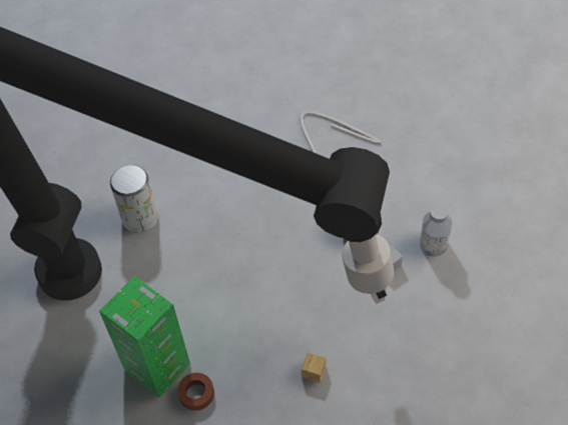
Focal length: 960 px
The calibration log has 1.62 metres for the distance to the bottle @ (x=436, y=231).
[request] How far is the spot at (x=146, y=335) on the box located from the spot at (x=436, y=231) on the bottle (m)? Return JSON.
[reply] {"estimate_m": 0.52}
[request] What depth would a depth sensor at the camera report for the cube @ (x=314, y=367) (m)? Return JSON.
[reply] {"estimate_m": 1.53}
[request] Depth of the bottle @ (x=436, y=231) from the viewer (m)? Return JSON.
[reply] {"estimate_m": 1.62}
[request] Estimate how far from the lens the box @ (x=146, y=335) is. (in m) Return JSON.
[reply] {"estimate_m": 1.38}
